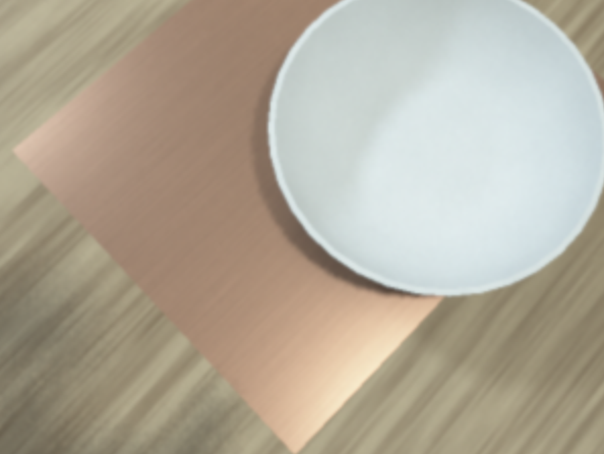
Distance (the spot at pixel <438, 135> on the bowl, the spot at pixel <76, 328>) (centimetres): 22.3
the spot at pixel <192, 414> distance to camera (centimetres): 42.1
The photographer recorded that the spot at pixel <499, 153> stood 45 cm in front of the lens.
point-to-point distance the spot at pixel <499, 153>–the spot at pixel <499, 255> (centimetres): 6.6
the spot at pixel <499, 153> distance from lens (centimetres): 45
